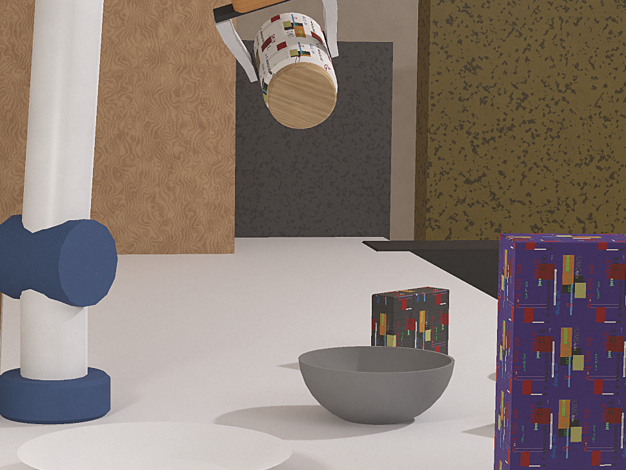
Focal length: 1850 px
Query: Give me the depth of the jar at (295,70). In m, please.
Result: around 1.8 m
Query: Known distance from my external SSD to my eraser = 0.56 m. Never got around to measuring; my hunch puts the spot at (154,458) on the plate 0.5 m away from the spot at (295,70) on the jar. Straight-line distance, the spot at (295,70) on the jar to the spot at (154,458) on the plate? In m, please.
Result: around 0.51 m
